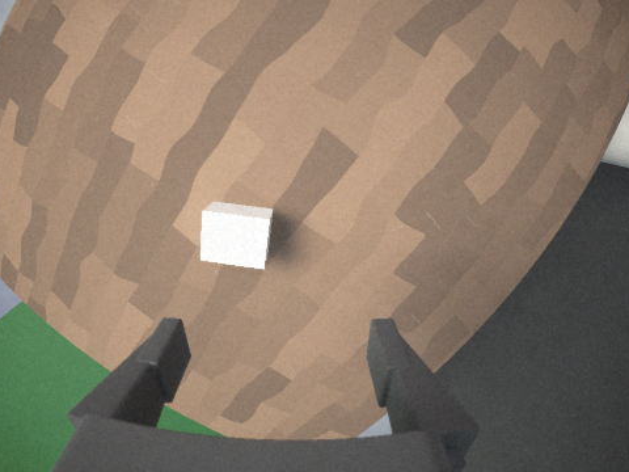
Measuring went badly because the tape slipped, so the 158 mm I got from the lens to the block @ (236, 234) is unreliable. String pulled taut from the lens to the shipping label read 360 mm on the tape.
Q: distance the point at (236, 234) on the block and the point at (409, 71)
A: 154 mm
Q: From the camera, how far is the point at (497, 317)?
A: 560 mm
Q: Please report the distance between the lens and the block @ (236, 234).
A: 187 mm
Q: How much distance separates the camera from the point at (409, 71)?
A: 185 mm
